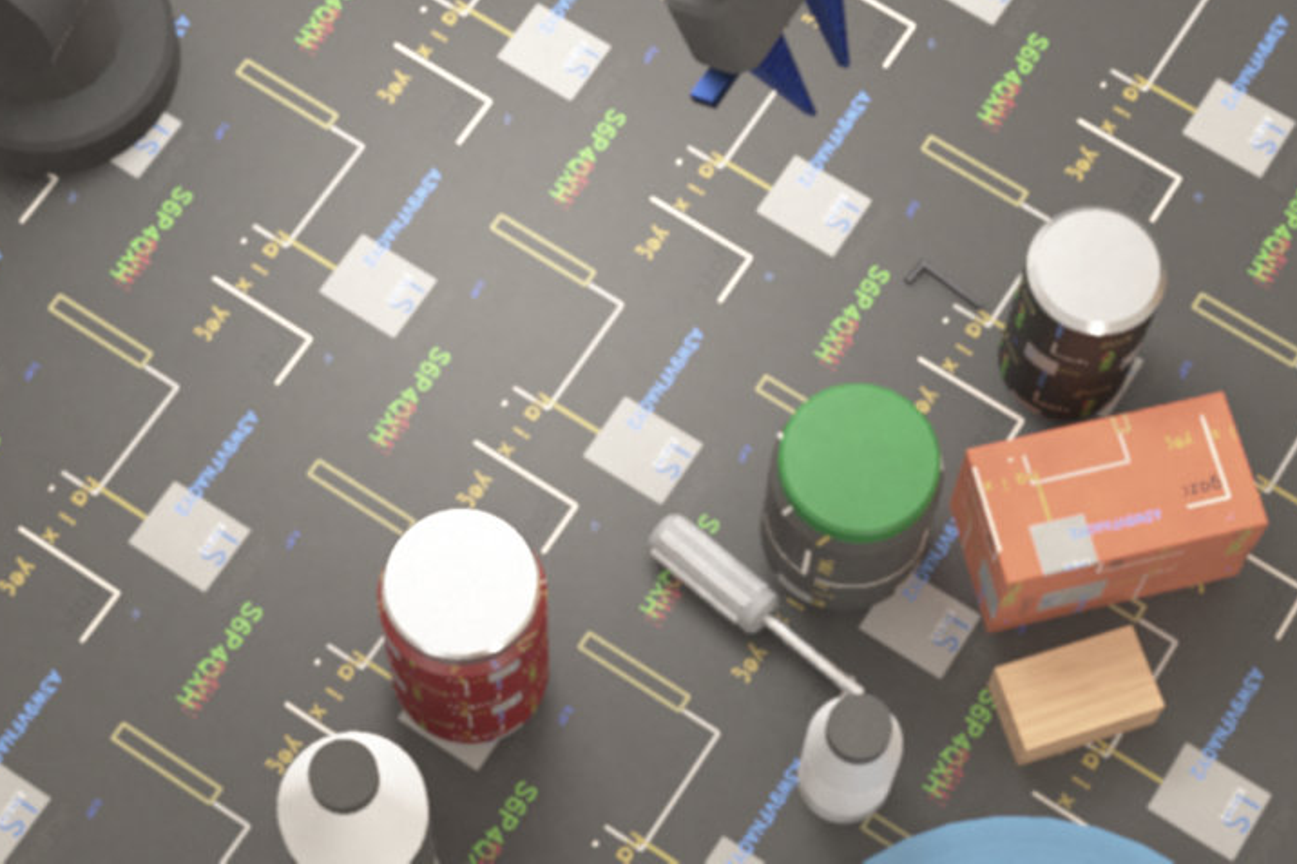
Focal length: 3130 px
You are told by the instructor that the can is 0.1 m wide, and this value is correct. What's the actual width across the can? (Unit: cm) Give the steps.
True span = 10.0 cm, as given
There's nothing to calculate: the width is 10.0 cm.
